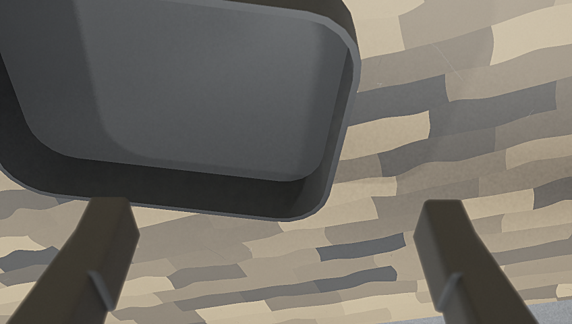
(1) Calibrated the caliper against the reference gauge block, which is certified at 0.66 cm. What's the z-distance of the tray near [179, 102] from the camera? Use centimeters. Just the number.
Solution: 25.7
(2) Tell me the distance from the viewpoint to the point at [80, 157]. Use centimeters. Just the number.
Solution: 29.2
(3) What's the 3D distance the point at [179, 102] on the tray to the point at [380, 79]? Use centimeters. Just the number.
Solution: 12.3
